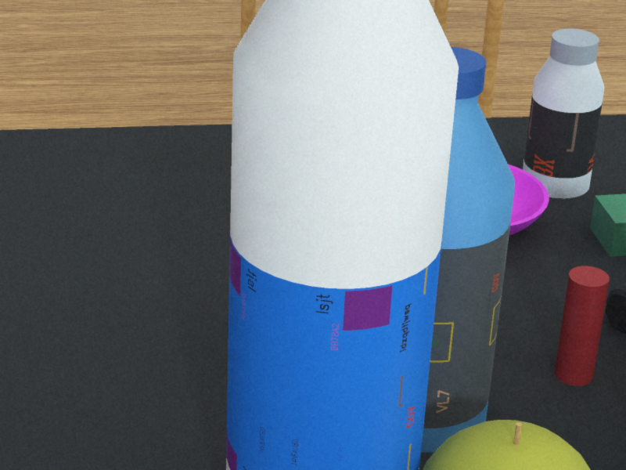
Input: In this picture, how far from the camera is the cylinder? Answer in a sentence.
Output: The camera is separated from the cylinder by 781 mm.
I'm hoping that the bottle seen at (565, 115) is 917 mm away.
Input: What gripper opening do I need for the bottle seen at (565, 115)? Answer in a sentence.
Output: Edge to edge, the bottle seen at (565, 115) spans 45 mm.
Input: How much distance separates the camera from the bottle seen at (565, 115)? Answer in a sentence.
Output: The range from the camera to the bottle seen at (565, 115) is 957 mm.
